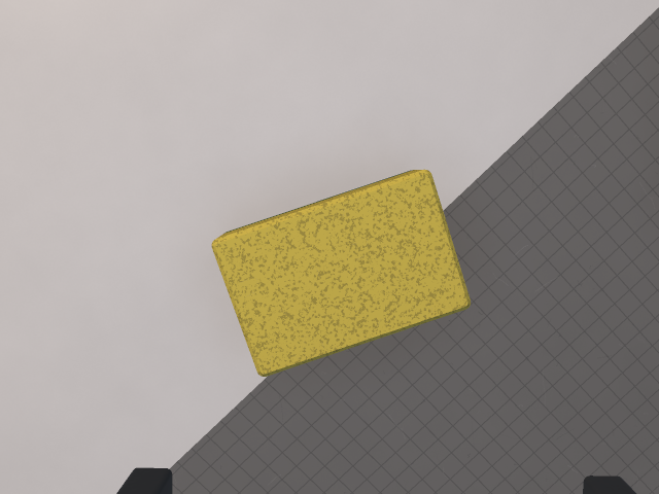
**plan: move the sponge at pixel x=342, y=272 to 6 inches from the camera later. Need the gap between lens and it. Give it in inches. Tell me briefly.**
Around 10.4 inches.

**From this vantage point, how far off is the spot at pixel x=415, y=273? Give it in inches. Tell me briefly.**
Roughly 10.5 inches.

